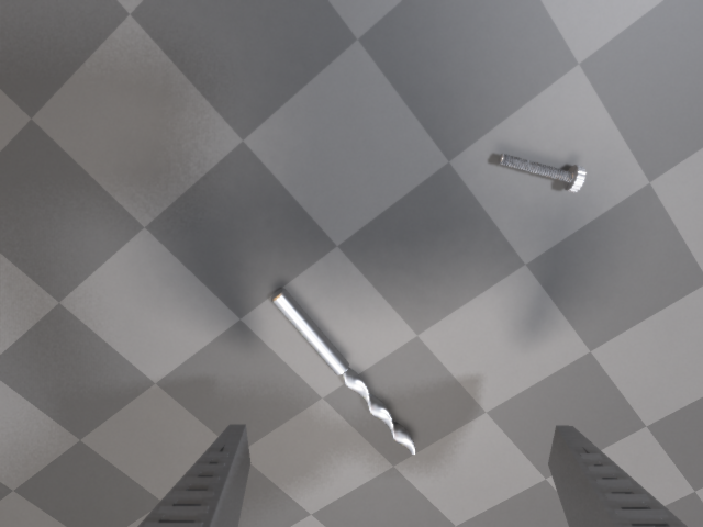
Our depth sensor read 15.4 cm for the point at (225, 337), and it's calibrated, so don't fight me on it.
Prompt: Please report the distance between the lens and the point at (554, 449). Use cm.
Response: 12.8

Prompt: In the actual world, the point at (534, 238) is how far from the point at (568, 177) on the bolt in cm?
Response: 1.9

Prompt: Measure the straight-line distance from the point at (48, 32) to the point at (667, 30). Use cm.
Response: 14

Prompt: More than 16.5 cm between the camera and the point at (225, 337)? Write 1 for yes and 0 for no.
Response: 0

